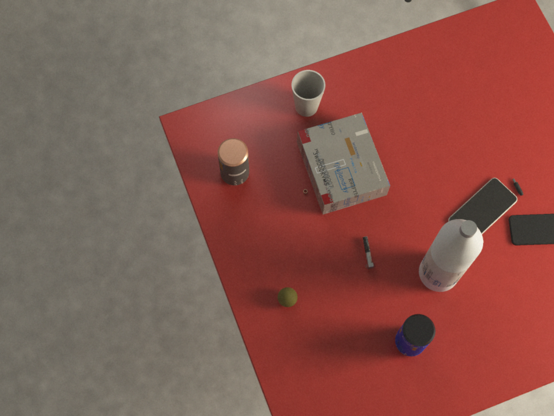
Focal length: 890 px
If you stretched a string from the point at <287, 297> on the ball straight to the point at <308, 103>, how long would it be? 44 centimeters
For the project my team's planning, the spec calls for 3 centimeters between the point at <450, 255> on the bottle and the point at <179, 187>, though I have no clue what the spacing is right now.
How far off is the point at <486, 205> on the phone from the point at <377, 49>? 46 centimeters
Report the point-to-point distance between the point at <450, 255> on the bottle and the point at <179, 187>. 143 centimeters
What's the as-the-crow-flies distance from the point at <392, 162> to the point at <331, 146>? 16 centimeters
